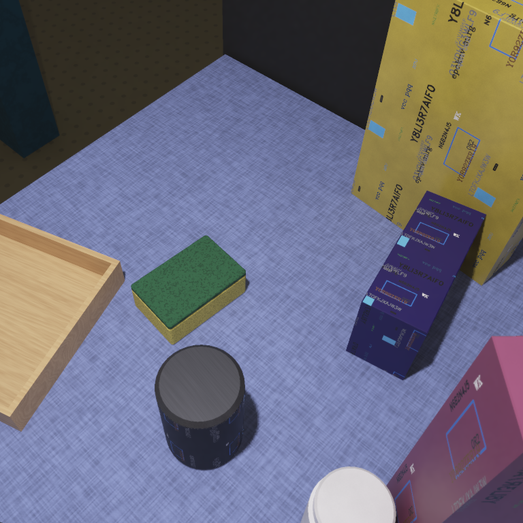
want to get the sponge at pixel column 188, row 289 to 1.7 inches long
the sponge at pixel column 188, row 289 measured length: 4.3 inches
